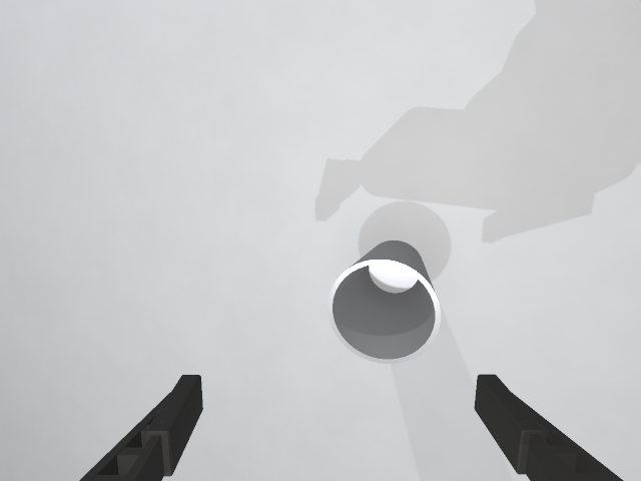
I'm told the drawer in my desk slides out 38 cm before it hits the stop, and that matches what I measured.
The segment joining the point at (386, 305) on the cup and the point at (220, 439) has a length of 25 cm.
